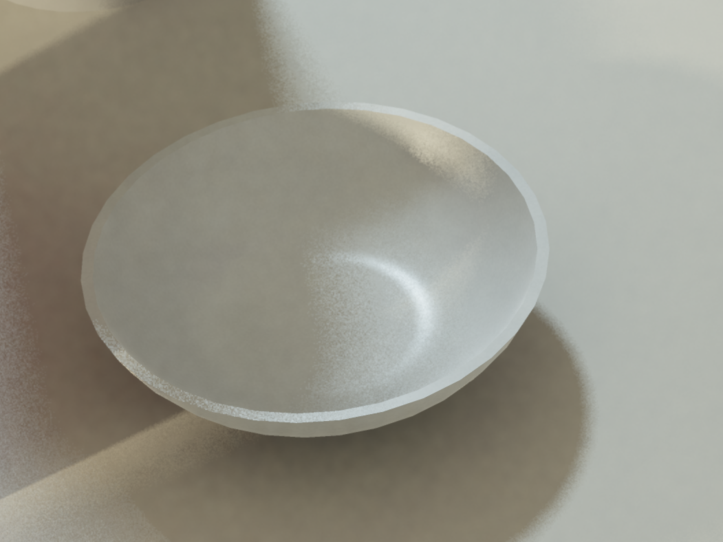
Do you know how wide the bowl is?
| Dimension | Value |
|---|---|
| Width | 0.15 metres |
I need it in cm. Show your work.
Physical size ≈ 15.0 cm (from the question)
So the width is 15.0 cm.
